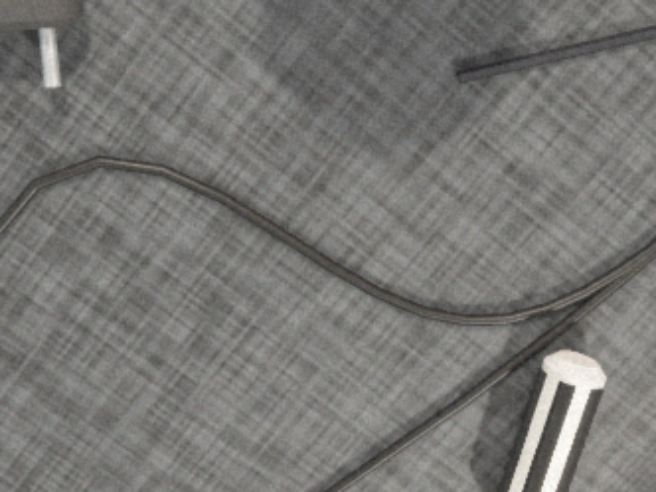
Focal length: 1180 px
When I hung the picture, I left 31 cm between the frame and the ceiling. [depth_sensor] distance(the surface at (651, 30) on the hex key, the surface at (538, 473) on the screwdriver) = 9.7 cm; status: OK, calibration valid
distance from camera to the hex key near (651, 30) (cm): 24.7
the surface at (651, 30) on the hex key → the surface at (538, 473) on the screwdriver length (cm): 9.7
